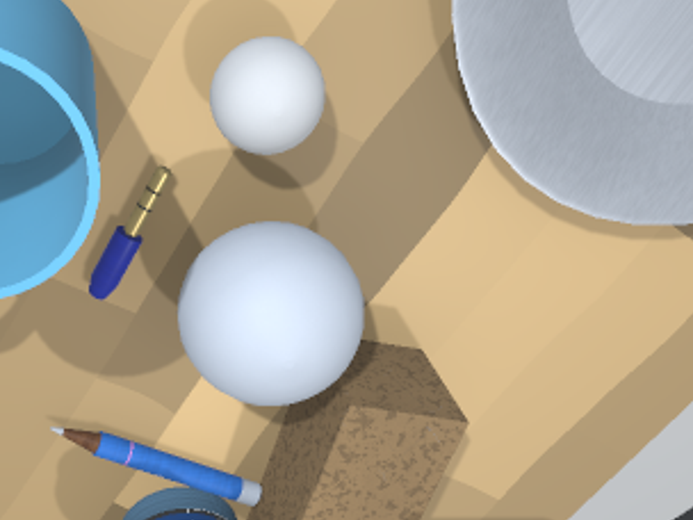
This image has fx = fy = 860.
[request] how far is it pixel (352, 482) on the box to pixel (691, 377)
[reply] 18.3 centimetres
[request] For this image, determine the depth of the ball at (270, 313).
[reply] 29.4 centimetres
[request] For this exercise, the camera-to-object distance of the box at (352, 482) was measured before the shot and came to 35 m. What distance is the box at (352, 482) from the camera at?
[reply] I think there's been a mix-up: it looks like 35.1 centimetres, not 35 m.
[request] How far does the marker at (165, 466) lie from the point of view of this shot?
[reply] 37.9 centimetres
